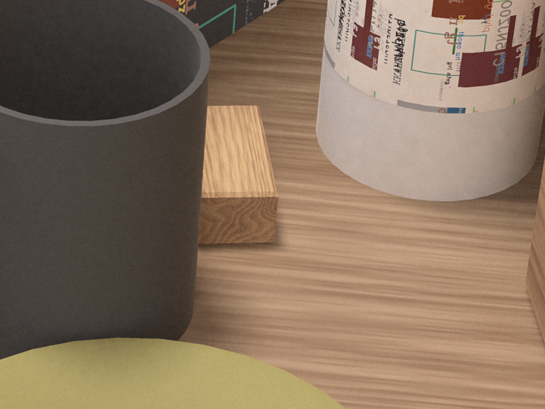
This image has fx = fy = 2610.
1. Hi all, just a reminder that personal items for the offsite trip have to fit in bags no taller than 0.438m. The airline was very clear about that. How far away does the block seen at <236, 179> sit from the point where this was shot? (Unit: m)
0.957m.
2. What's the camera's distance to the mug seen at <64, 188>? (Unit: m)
0.848m.
